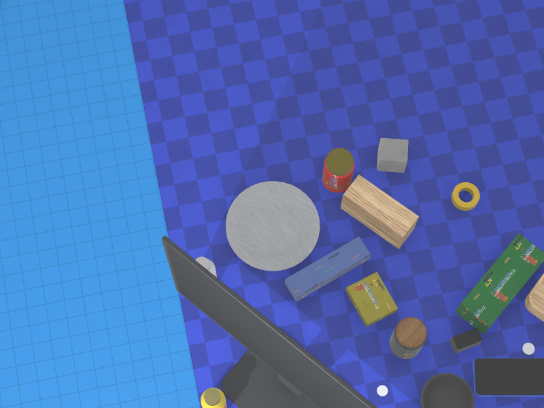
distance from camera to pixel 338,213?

7.9 feet

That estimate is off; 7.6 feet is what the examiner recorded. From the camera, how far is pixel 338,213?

7.6 feet

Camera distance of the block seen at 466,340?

7.2 feet

